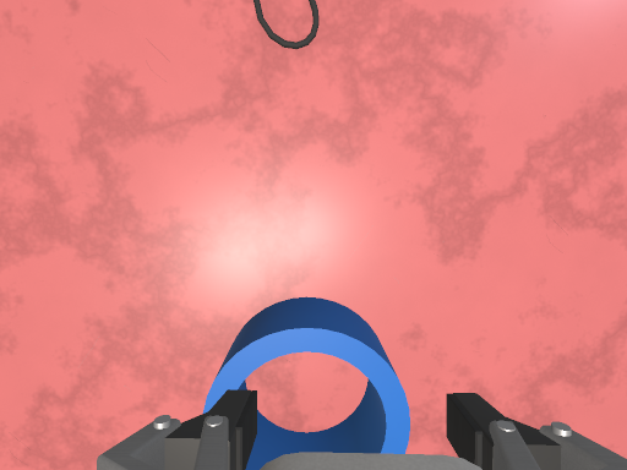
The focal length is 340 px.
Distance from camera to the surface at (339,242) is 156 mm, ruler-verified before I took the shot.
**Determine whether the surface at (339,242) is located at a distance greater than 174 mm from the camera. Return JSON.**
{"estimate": false}

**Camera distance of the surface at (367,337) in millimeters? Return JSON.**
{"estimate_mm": 134}

